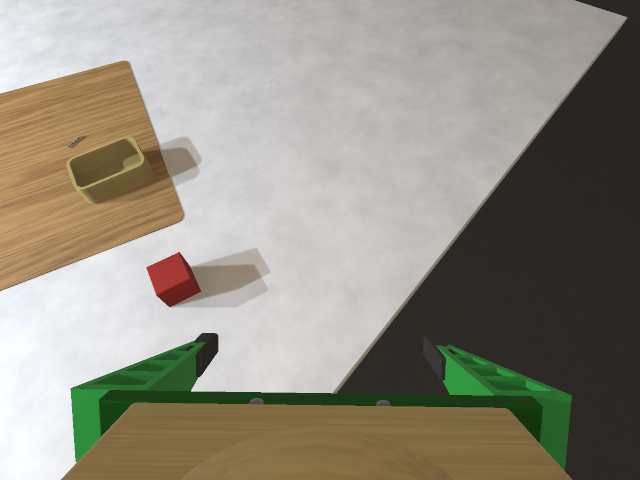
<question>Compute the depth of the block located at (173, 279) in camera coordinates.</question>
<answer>~376 mm</answer>
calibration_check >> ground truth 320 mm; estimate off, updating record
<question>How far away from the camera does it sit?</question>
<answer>320 mm</answer>
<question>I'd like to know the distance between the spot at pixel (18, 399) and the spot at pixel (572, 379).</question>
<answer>~1250 mm</answer>
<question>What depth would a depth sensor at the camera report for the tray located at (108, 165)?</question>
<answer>~433 mm</answer>
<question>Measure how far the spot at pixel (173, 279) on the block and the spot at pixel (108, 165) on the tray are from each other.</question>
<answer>~215 mm</answer>
